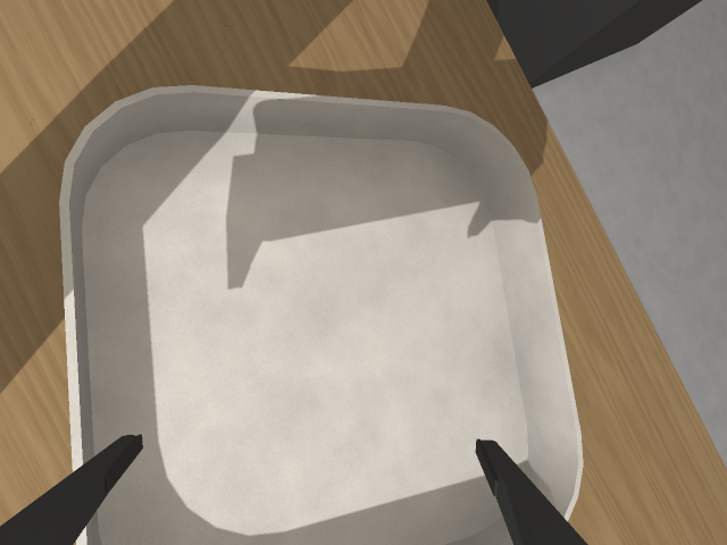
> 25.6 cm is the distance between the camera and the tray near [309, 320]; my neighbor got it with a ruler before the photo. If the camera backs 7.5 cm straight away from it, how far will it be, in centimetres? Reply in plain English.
That comes to 33.1 cm.
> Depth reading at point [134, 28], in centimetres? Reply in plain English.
The depth is 25.1 cm.
